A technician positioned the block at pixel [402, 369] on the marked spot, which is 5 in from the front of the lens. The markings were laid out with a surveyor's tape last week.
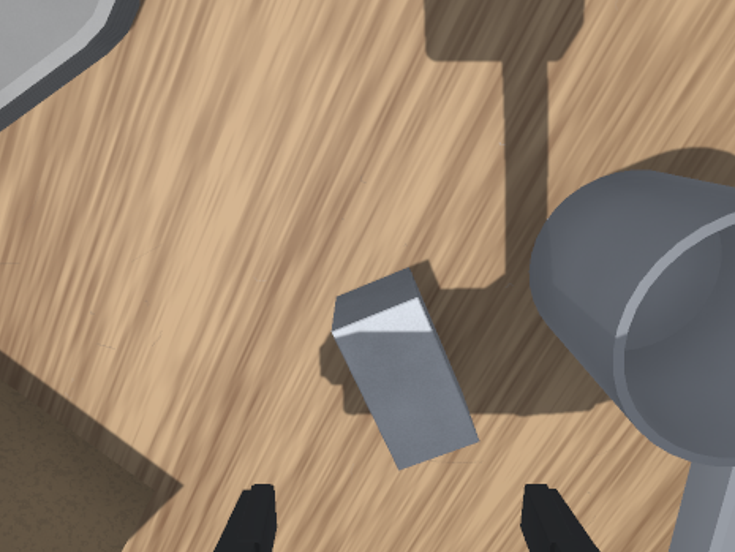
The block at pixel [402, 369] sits 5 in from the camera.
